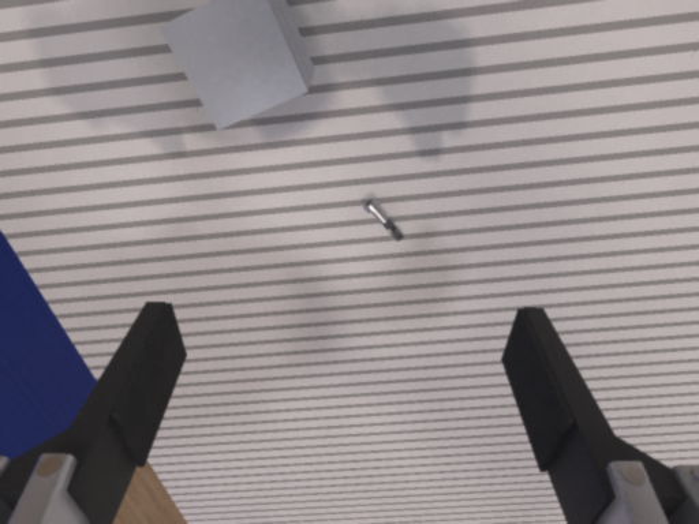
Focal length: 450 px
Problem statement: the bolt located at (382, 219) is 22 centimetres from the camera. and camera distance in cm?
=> 22
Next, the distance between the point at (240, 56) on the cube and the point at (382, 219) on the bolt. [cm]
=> 10
